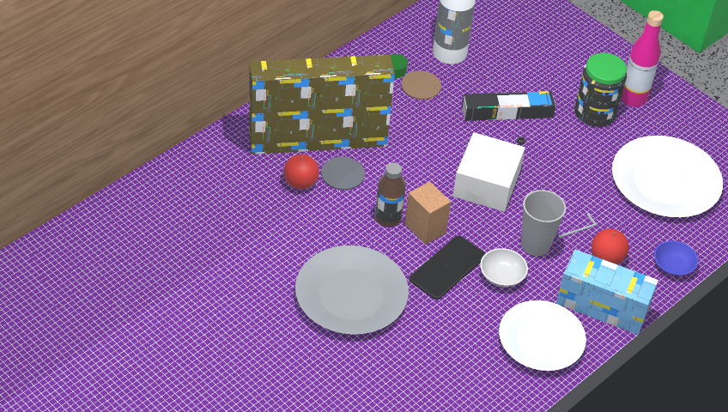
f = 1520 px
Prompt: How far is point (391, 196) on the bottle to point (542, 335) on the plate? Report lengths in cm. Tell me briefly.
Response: Around 39 cm.

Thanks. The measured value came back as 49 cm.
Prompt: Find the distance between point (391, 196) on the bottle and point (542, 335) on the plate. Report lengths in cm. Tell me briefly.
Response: 49 cm

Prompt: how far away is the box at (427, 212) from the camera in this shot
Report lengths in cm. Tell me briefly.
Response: 362 cm.

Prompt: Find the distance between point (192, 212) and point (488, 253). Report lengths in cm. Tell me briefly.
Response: 73 cm

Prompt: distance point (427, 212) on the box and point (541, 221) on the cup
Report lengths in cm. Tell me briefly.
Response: Straight line: 27 cm.

